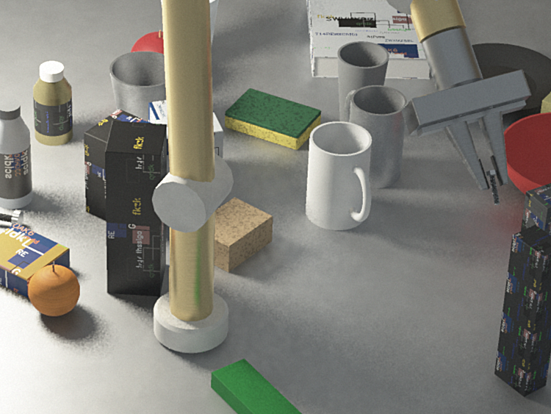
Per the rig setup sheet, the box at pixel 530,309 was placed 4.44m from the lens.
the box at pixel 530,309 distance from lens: 4.44m.
